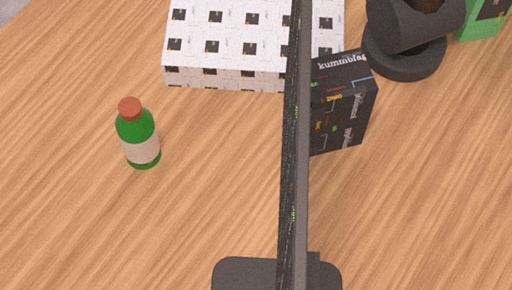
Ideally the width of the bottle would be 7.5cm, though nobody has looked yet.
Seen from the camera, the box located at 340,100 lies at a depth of 85cm.
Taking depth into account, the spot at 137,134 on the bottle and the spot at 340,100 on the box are 26.3cm apart.
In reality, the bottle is 4.8cm wide.
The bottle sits 87.5cm from the camera.
